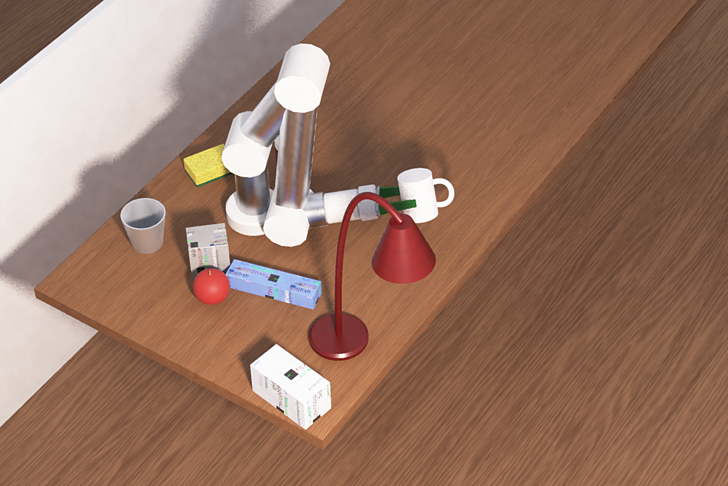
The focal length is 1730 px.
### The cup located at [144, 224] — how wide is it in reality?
0.08 m

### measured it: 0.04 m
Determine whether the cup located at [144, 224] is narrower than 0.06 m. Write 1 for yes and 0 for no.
1

